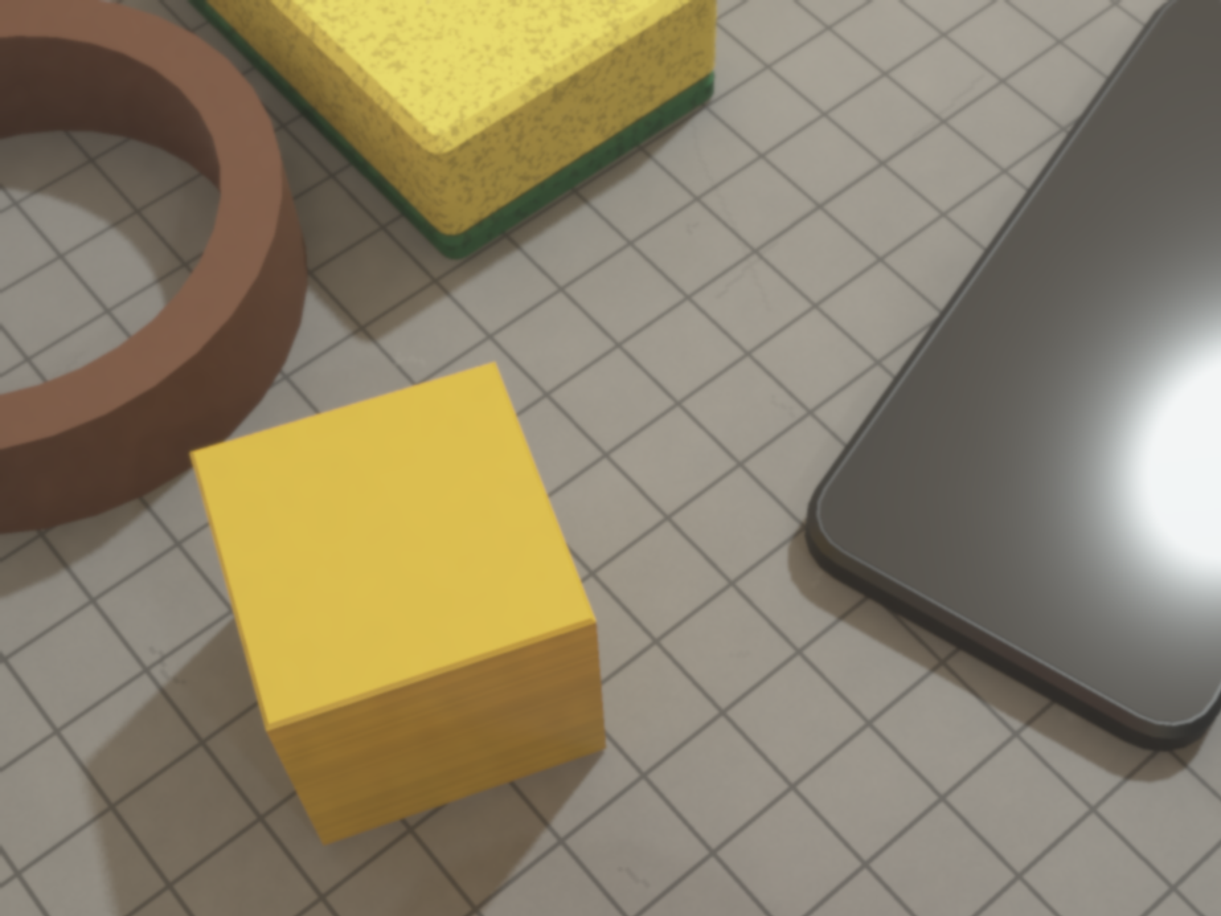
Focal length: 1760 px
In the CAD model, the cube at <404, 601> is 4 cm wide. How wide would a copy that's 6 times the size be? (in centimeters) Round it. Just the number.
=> 24
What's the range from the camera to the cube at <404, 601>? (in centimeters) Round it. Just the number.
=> 21
